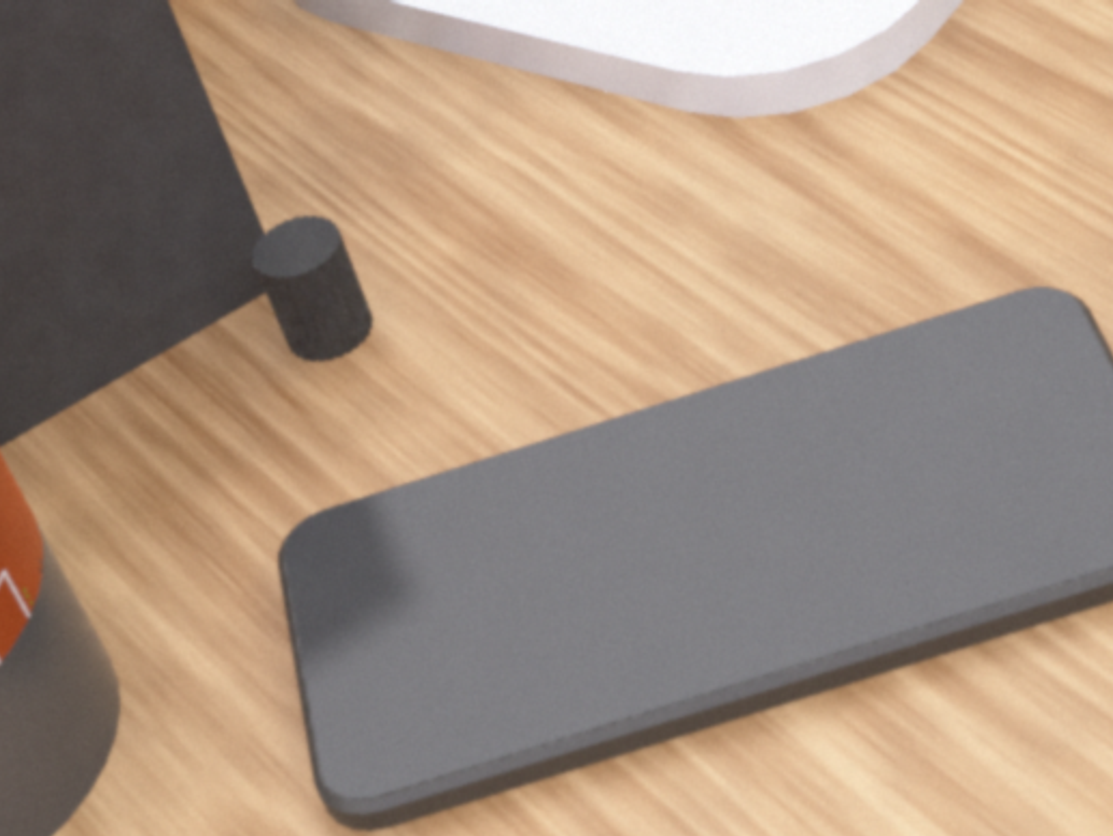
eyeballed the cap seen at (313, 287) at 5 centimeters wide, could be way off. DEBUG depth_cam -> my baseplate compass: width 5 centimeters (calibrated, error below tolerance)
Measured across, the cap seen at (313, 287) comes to 2 centimeters.
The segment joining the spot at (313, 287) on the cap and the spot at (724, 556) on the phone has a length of 11 centimeters.
